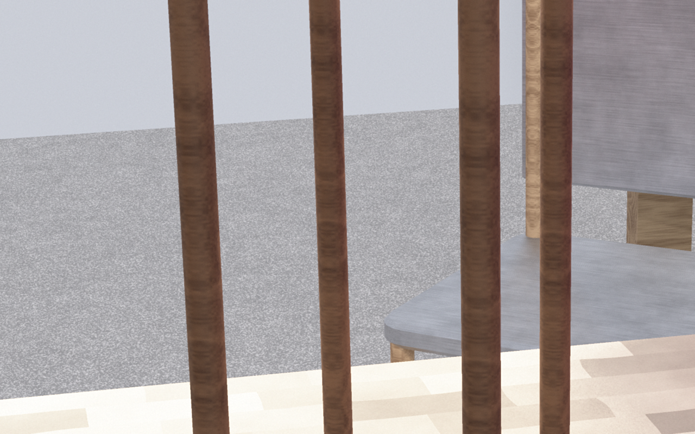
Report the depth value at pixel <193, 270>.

roughly 15.9 inches

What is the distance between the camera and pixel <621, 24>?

roughly 82.9 inches

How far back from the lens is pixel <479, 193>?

roughly 14.9 inches

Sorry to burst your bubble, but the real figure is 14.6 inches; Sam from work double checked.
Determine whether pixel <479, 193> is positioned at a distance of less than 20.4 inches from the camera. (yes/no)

yes

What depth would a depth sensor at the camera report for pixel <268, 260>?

roughly 144.3 inches

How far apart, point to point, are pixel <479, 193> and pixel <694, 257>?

roughly 69.4 inches

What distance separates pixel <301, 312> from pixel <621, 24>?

roughly 54.8 inches

